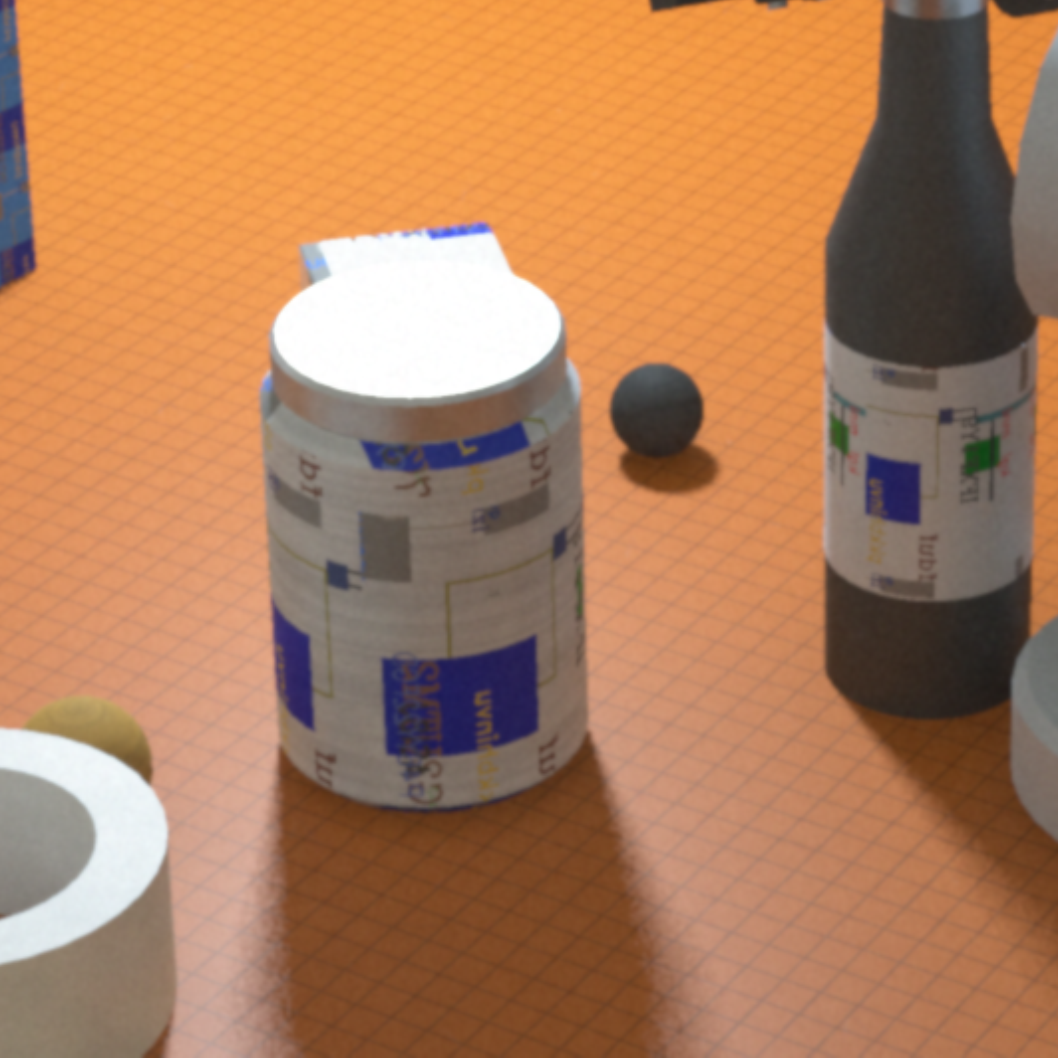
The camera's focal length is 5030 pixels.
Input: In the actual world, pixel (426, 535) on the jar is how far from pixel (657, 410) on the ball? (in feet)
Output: Approx. 0.7ft.
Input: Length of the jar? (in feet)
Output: Approx. 0.5ft.
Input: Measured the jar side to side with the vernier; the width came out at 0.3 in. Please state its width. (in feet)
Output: I think there's been a mix-up: it looks like 0.3ft, not 0.3 in.
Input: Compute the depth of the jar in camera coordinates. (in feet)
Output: Approx. 4.5ft.
